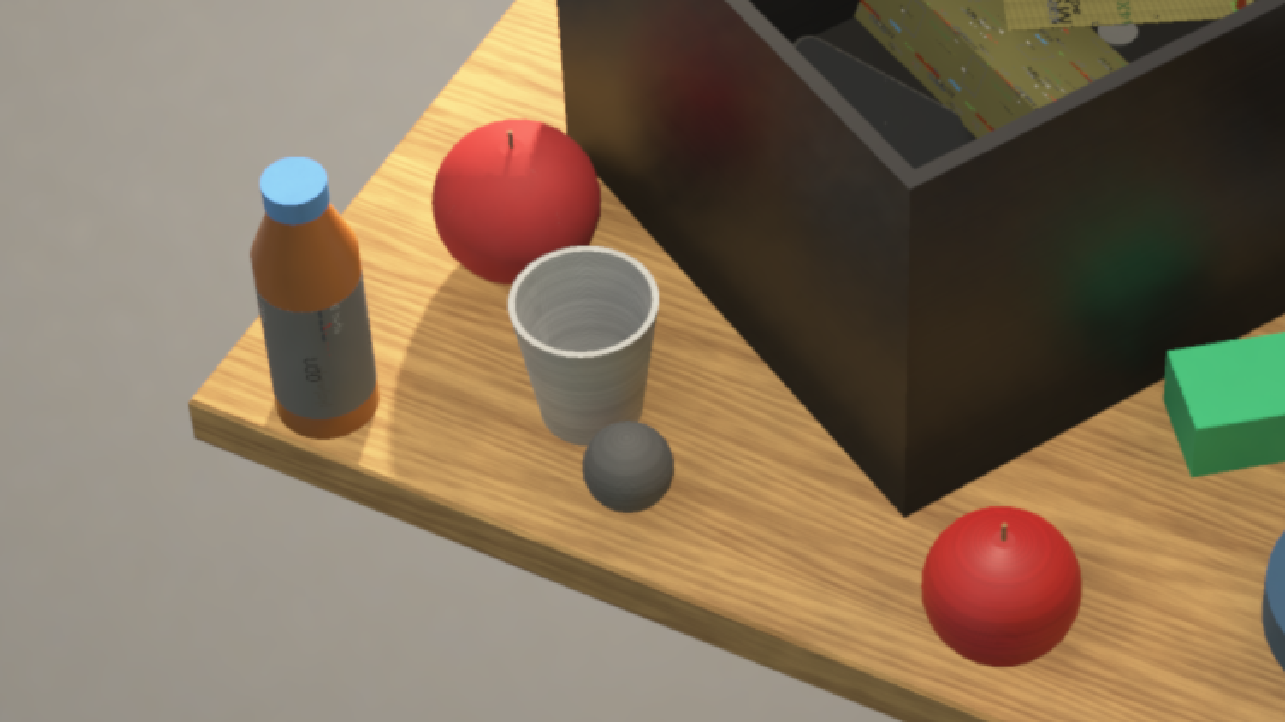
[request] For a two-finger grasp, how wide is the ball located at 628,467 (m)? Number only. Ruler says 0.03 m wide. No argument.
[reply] 0.03
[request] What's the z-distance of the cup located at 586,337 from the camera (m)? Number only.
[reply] 1.29
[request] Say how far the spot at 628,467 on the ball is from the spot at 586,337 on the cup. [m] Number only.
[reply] 0.07
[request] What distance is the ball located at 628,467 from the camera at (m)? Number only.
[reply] 1.23
